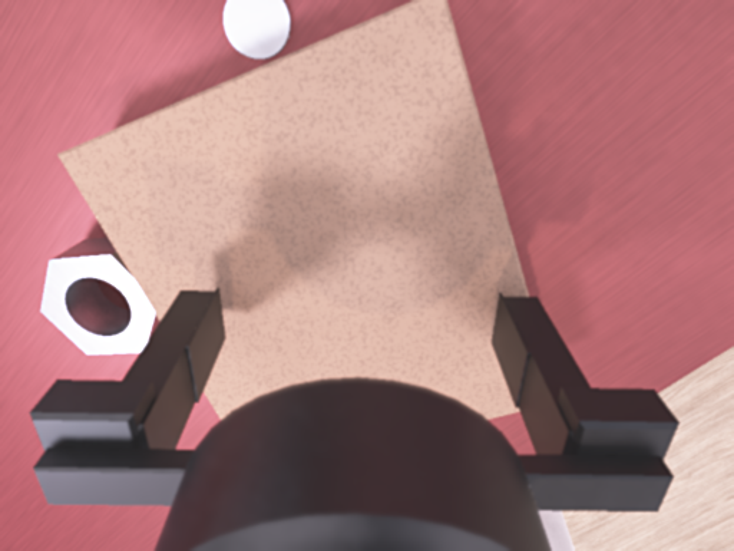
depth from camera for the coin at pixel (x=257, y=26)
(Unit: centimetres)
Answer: 15.3 cm.
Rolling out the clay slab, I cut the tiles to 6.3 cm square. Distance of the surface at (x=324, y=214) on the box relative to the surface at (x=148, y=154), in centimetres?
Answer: 5.3 cm.
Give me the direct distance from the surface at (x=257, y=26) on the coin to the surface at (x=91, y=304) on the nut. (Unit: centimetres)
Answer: 12 cm.
